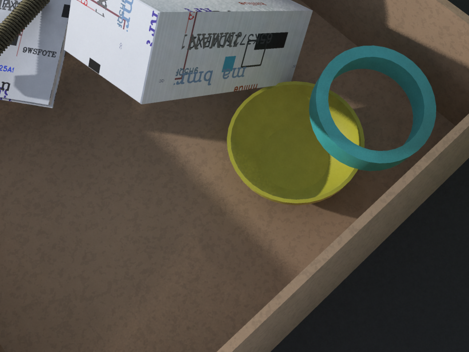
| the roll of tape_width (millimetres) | 94 |
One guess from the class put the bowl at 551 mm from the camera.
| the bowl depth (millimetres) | 557 |
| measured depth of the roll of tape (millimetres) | 524 |
